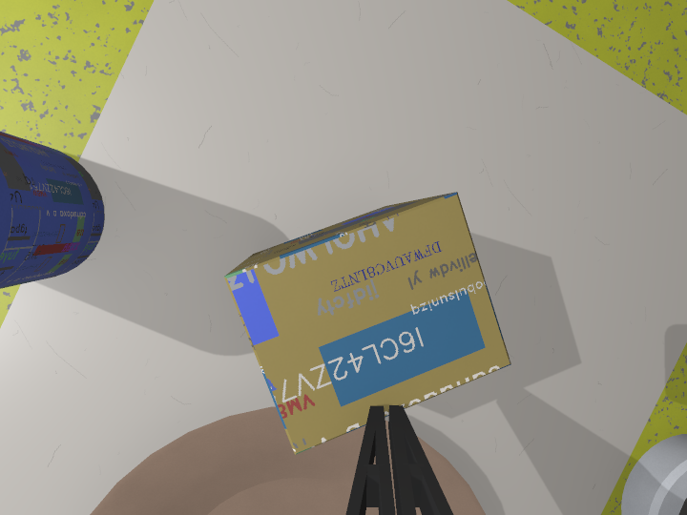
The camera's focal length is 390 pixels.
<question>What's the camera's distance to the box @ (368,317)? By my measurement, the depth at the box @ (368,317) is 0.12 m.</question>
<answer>0.12 m</answer>
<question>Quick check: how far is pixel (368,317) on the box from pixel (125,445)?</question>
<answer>0.17 m</answer>
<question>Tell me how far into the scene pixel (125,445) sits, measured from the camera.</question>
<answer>0.21 m</answer>
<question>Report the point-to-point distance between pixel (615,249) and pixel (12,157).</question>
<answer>0.29 m</answer>
